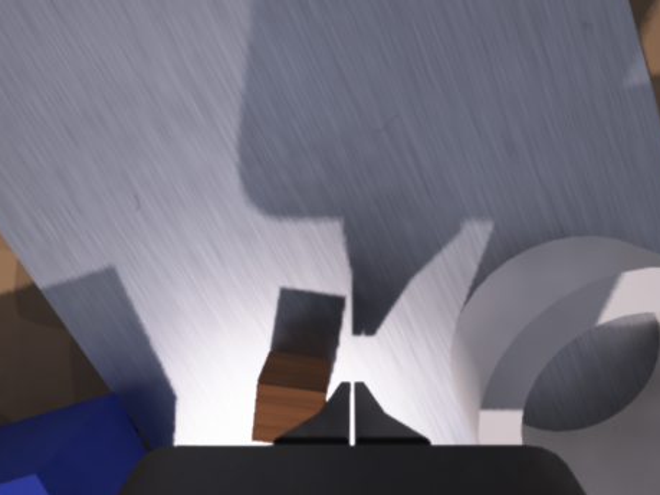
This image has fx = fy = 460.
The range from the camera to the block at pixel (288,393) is 6.6 in.
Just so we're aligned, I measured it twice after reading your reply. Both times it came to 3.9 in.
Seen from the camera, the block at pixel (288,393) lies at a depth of 3.9 in.
